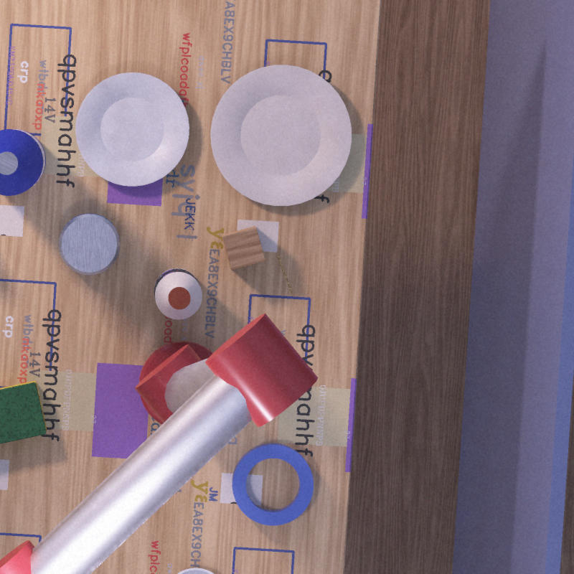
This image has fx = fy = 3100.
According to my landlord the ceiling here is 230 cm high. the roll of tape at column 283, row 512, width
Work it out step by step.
Distance from the camera ≈ 433.4 cm
Opposite edges: (232, 484), (313, 484)
Apparent size = 313 − 232 = 81 px
Actual size = distance from the camera × apparent size / focal length = 433.4 × 81 / 3100 = 11.3 cm
